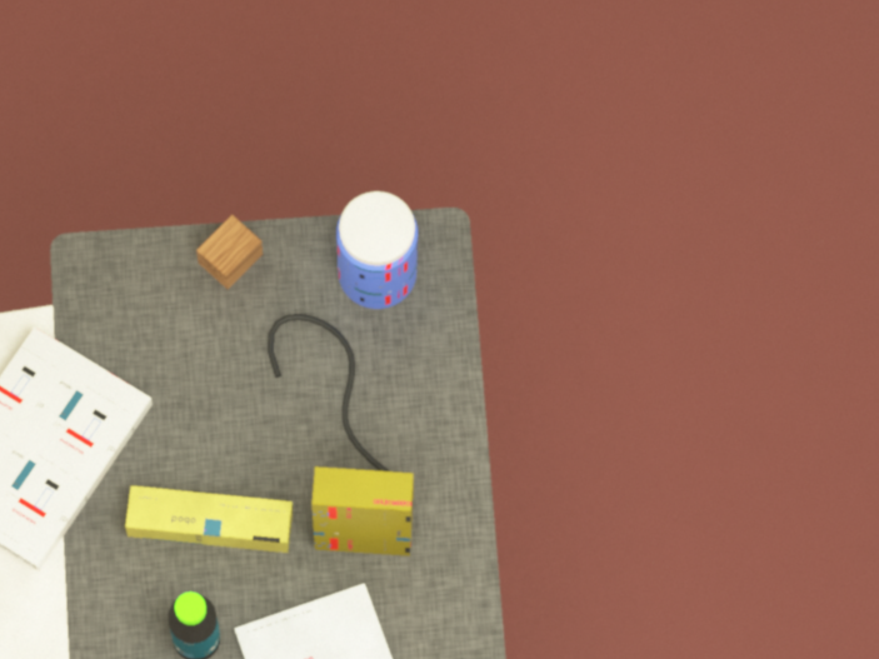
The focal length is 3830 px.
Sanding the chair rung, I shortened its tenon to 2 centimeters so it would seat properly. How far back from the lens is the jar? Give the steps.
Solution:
Real size ≈ 8.0 cm
Edges: (338, 250), (416, 250)
Size in the image = 416 − 338 = 78 px
Depth = focal length × real size ÷ size in the image = 3830 × 8.0 ÷ 78 = 392.8 cm
